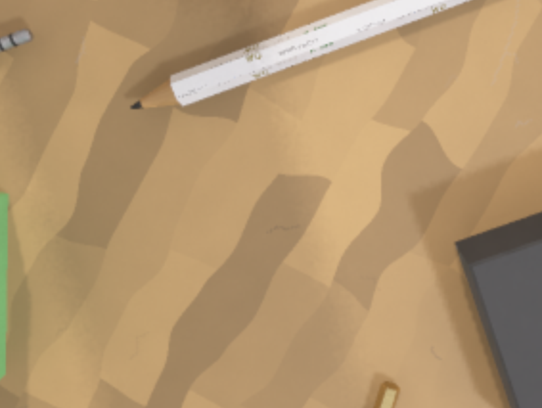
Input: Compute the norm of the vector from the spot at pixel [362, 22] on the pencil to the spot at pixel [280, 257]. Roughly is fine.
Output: 7 cm
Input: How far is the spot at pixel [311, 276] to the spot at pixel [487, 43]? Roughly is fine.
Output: 8 cm
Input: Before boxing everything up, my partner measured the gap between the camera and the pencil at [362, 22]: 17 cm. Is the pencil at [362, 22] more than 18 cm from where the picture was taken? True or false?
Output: false
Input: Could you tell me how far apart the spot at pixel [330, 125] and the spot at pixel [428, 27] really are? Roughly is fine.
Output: 3 cm
